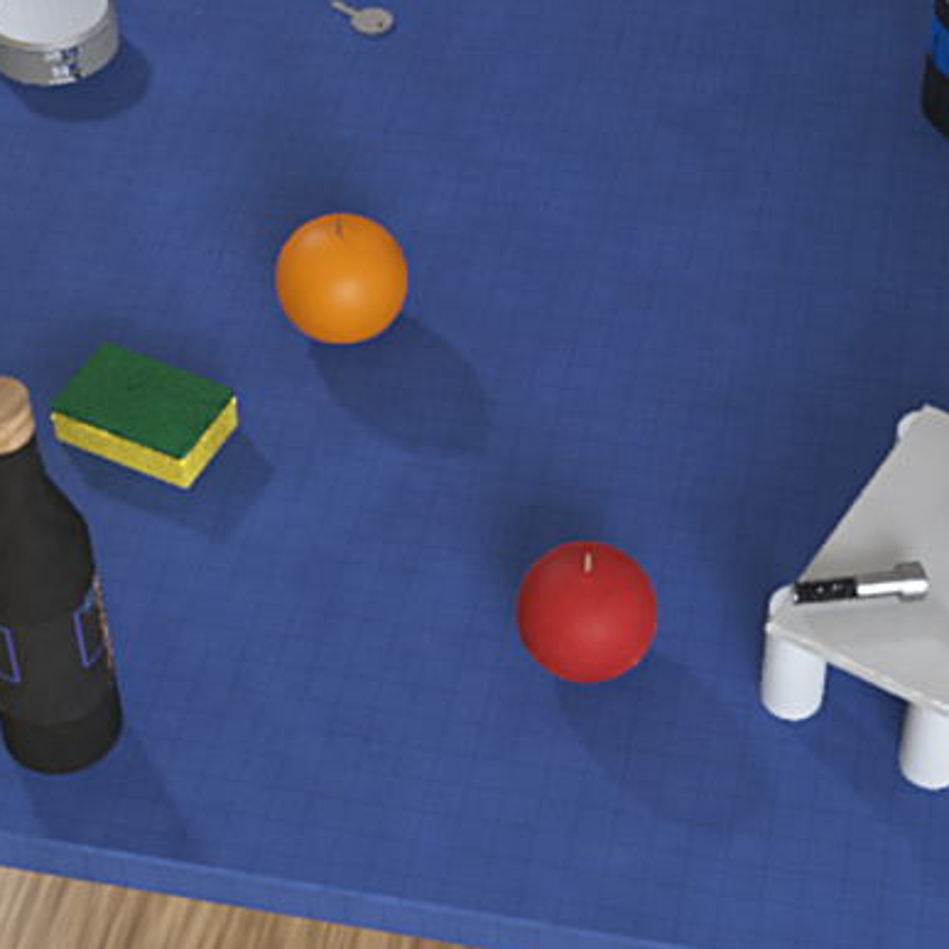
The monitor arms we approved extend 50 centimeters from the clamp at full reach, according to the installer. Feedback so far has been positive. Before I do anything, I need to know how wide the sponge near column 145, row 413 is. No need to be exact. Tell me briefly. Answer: About 6 centimeters.
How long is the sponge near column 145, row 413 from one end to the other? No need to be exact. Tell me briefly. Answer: 9 centimeters end to end.
